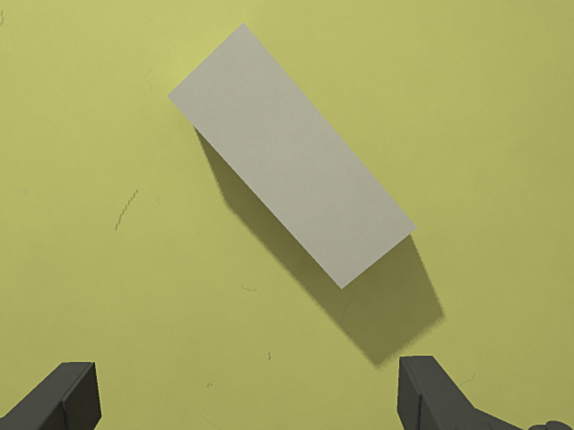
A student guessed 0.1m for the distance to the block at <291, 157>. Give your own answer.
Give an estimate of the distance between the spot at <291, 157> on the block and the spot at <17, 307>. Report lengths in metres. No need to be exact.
Approximately 0.11m.
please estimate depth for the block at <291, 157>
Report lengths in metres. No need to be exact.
Maybe 0.12m.
